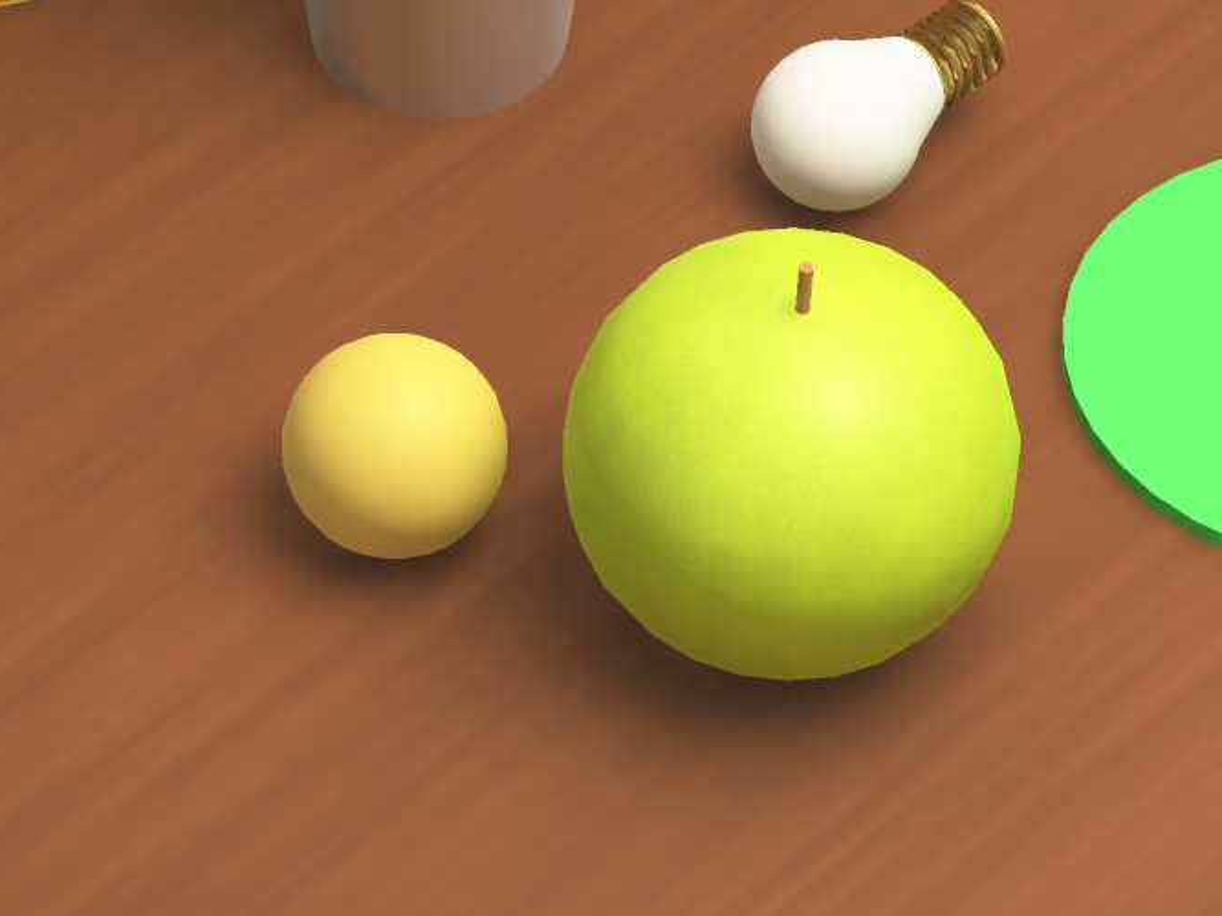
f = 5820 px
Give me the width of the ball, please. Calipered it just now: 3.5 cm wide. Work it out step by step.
Actual span ≈ 3.5 cm (your figure)
There's nothing to calculate: the width is 3.5 cm.
